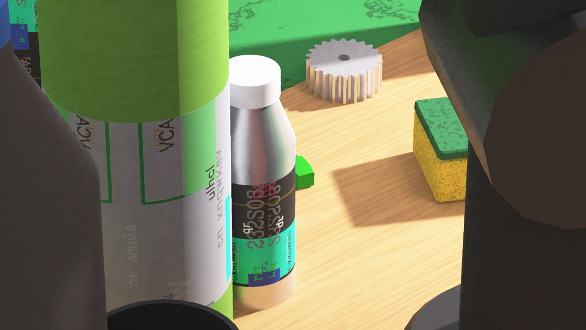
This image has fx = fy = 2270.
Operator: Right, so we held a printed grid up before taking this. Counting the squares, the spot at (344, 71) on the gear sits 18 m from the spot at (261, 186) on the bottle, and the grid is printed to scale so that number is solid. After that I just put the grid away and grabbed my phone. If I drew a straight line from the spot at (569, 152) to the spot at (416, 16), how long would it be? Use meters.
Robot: ~0.478 m
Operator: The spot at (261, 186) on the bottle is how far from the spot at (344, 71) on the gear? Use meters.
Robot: About 0.221 m, going by the photo. Is 18 m a typo?
